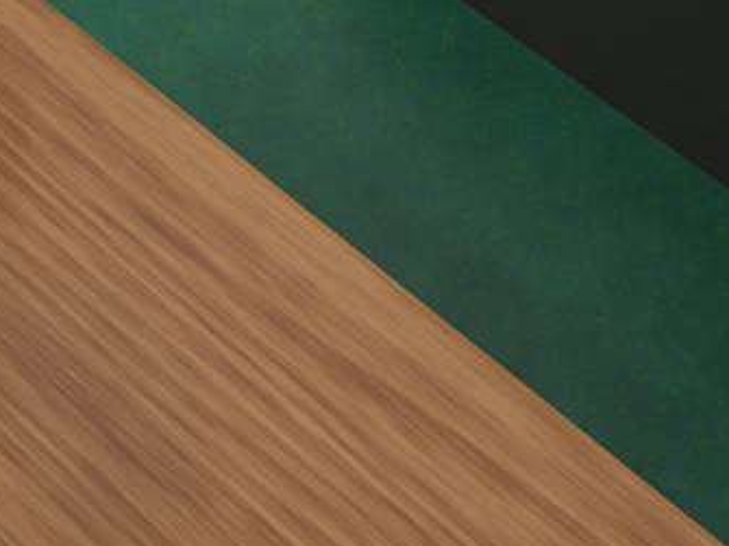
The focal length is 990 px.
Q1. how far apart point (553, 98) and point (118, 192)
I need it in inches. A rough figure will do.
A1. 36

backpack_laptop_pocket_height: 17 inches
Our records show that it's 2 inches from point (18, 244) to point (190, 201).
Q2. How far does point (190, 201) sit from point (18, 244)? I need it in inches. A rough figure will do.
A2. 2

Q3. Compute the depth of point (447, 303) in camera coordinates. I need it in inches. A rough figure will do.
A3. 44

